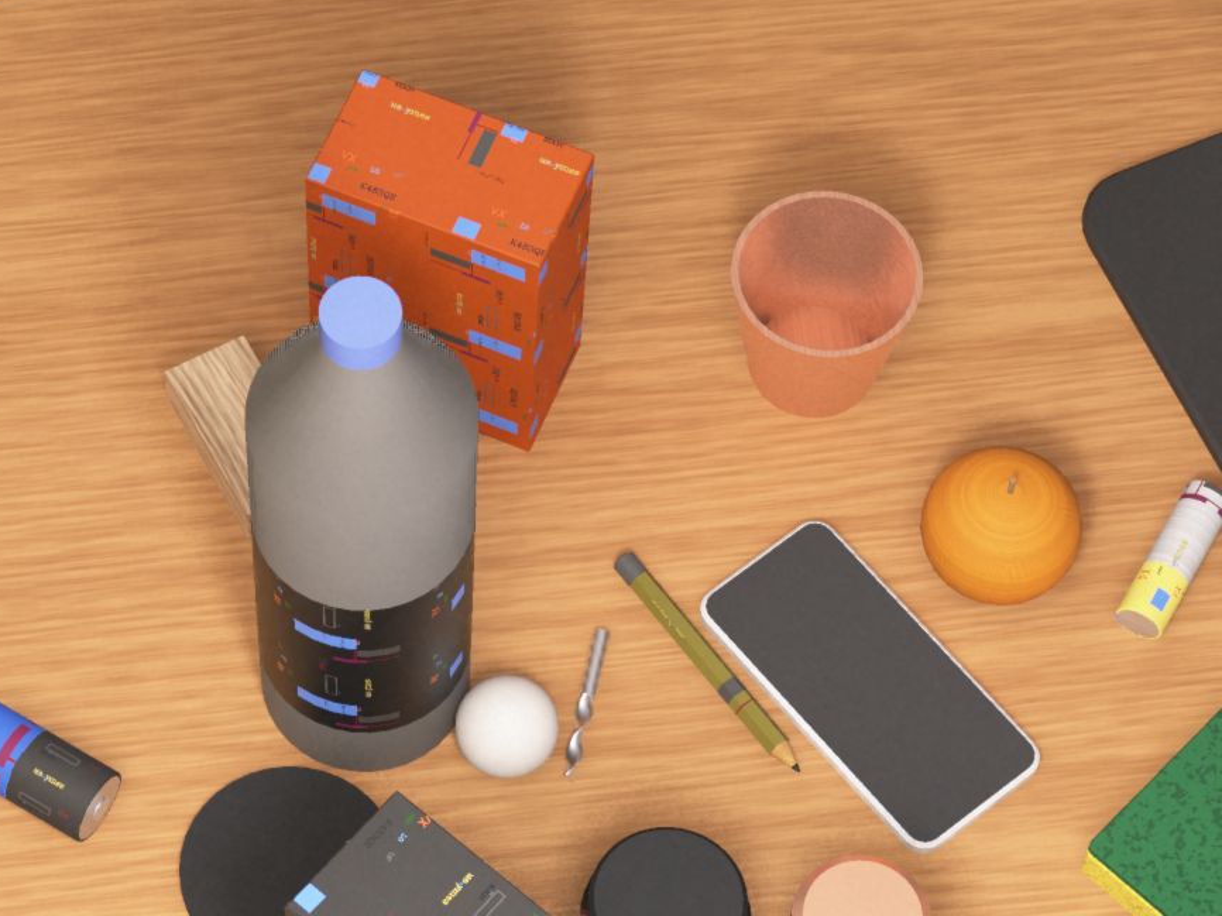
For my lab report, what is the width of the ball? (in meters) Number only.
0.04
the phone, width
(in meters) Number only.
0.07
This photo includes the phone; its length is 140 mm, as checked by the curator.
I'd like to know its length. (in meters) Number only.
0.14
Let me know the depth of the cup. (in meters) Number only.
1.89
